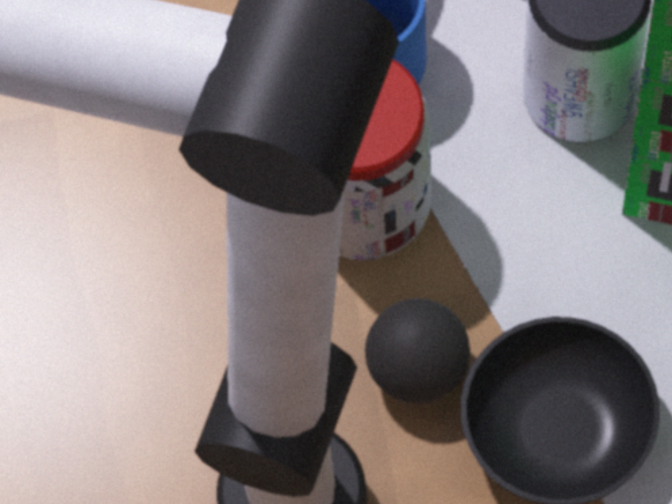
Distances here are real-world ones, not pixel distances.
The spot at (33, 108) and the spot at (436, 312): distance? 0.276 metres
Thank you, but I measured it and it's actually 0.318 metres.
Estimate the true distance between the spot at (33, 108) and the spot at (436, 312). 0.318 metres
